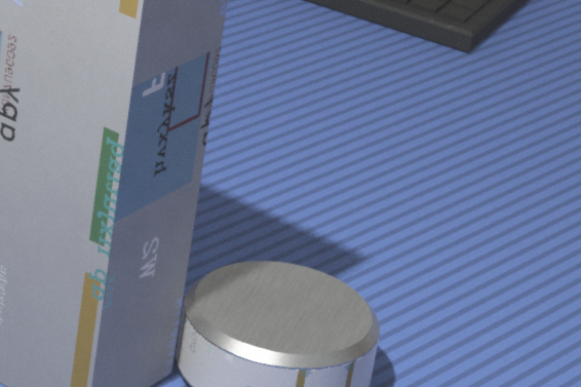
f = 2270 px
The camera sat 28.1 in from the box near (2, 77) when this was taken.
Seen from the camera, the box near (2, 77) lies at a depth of 28.1 in.
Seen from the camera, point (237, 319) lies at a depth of 30.1 in.
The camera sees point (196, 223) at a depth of 34.6 in.
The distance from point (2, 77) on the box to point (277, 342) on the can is 5 in.
